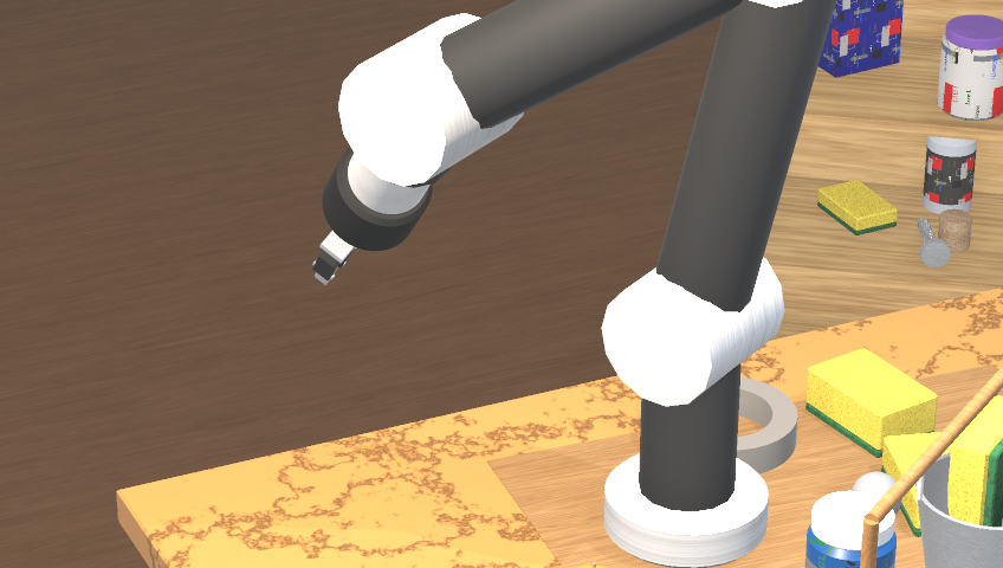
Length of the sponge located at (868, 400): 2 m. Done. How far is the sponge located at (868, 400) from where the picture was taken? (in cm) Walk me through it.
2 m can't be right, so I'll go by the picture.
True size ≈ 9.7 cm
Edges: (814, 366), (918, 433)
Size in pixels = √((918 − 814)² + (433 − 366)²) = 124 px
Focal length ≈ 3240 px
Depth = focal length × true size ÷ size in pixels = 3240 × 9.7 ÷ 124 = 253.5 cm
